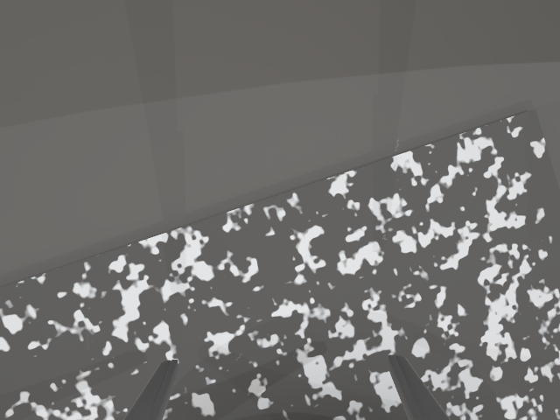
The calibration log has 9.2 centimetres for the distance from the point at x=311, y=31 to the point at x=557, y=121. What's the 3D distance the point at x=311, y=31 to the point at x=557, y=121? Straight line: 9.2 centimetres.
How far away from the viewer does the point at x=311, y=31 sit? The depth is 13.6 centimetres.
